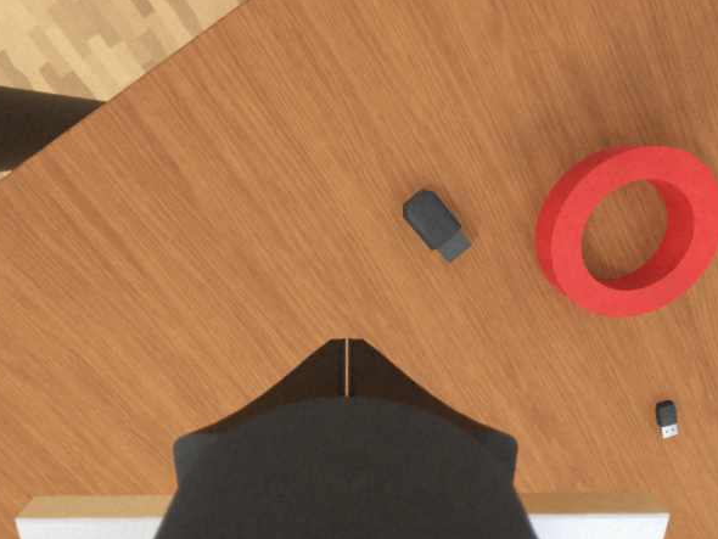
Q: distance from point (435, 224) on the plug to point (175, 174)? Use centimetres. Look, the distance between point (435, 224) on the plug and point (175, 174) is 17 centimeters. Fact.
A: 17
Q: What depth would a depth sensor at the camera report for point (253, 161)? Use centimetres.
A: 27.3
